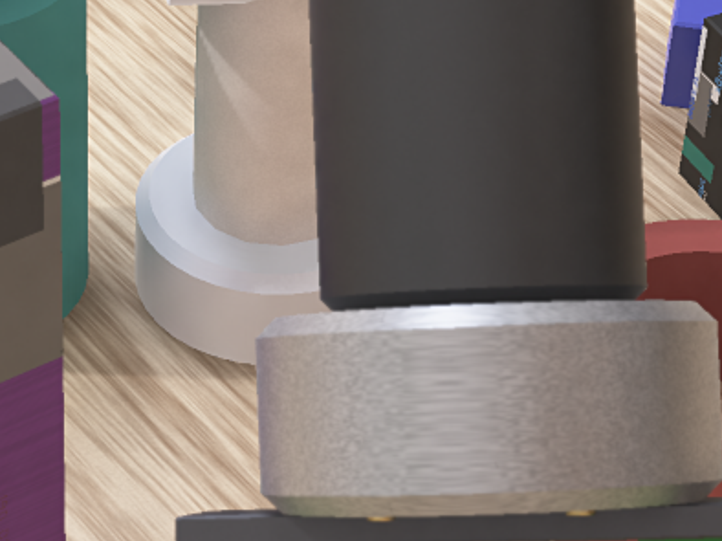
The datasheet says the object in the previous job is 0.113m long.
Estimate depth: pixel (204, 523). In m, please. 0.496
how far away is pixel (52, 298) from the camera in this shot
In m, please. 0.625
